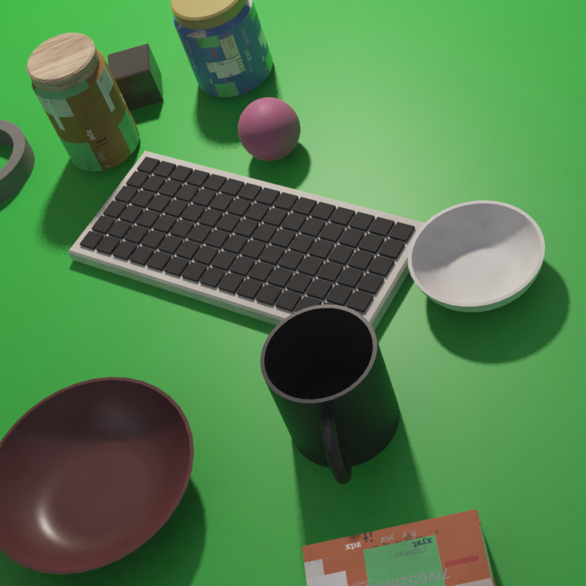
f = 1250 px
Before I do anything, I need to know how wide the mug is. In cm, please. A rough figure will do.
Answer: 8 cm
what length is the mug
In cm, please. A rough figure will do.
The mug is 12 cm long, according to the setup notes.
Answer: 12 cm
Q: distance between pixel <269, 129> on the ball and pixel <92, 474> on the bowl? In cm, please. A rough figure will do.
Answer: 34 cm
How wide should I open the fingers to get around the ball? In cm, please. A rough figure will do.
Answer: 5 cm
